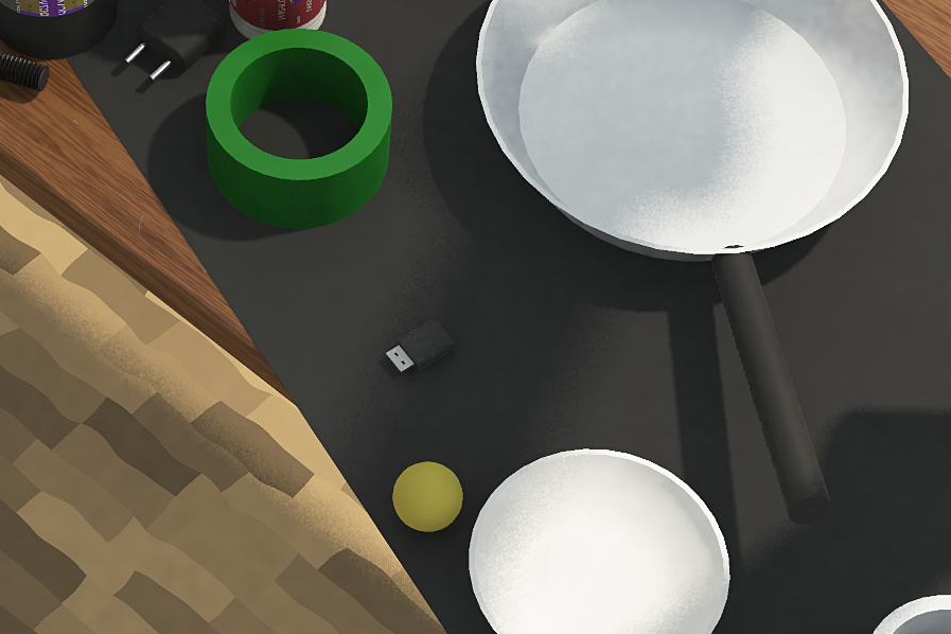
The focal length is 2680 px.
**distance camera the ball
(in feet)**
4.5

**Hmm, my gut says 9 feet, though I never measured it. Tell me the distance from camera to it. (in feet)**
4.5

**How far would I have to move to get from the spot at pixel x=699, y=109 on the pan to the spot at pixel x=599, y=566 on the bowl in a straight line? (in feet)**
1

